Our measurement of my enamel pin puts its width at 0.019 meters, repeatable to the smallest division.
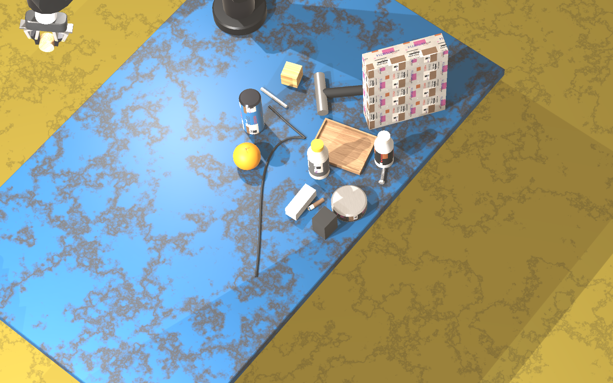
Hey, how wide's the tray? 0.14 meters.
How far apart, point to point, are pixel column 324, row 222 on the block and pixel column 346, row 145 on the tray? 0.25 meters.
